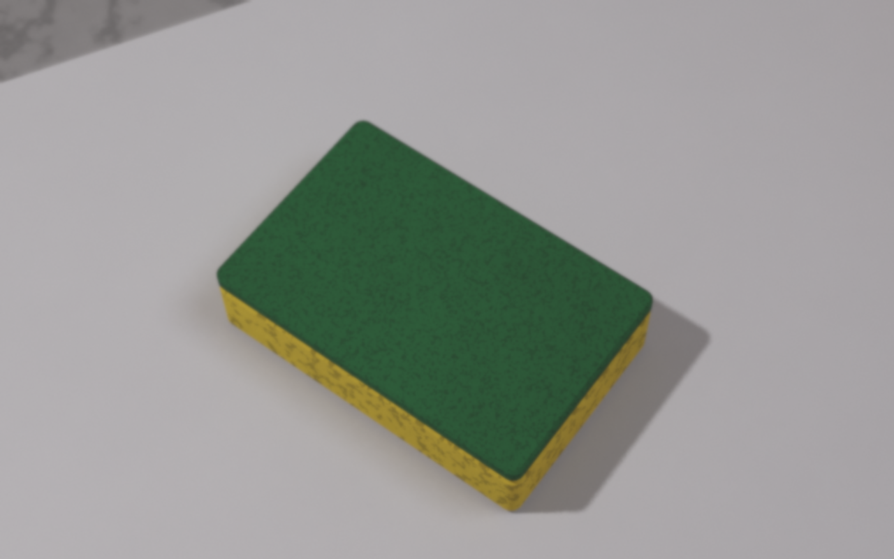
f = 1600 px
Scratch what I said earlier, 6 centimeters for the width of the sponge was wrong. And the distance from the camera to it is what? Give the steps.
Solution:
Actual size: about 7.6 cm
Endpoints: (360, 410), (501, 202)
Apparent size = sqrt((501 - 360)^2 + (410 - 202)^2) = 251 px
Distance = focal length * actual size / apparent size = 1600 * 7.6 / 251 = 48.4 cm
